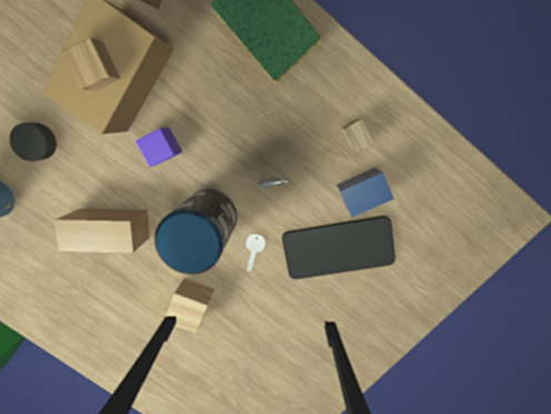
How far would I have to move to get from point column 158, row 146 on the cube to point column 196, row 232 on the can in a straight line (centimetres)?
12.7 cm
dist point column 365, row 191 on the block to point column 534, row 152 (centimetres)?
111.5 cm
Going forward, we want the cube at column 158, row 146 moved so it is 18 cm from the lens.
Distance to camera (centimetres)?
41.7 cm
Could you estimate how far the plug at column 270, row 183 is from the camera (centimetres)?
44.8 cm
